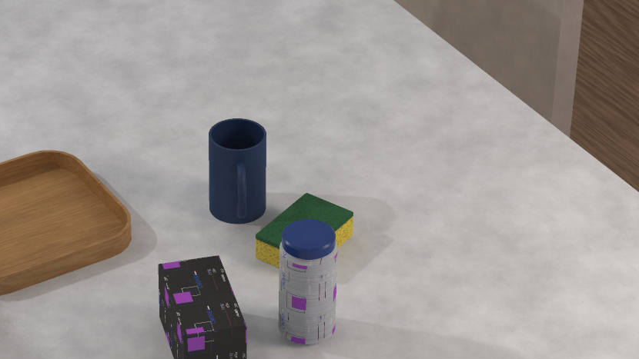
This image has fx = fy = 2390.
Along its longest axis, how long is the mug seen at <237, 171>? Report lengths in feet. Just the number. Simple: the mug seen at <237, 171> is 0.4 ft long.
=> 0.4
